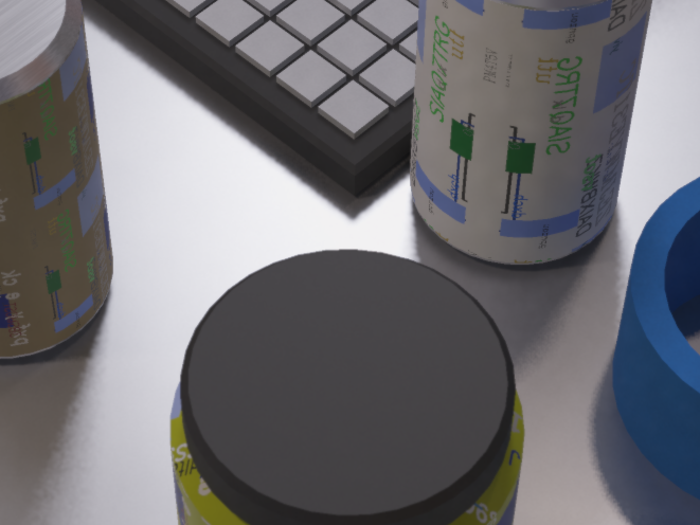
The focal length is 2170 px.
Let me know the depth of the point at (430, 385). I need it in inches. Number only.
19.5
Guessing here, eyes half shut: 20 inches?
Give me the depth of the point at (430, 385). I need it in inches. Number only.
19.5
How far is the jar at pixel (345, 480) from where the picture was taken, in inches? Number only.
18.9
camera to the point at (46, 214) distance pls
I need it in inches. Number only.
23.8
